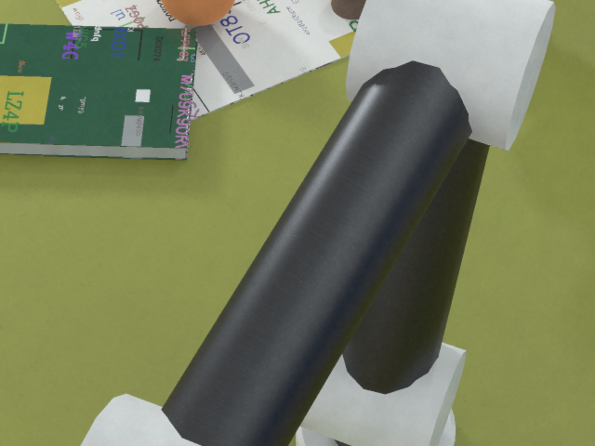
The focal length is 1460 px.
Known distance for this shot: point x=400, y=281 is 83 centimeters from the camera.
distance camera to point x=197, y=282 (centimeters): 106
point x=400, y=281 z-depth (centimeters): 83
